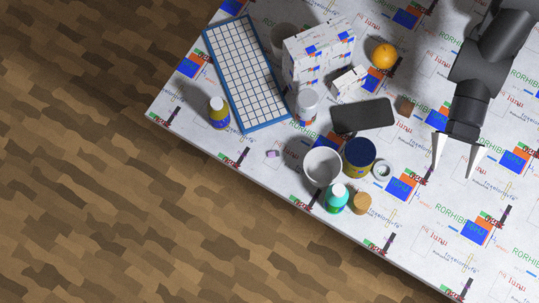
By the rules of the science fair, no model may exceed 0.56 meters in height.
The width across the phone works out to 0.07 meters.
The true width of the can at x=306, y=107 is 0.05 meters.
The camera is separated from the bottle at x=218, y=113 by 1.75 meters.
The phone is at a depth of 1.85 meters.
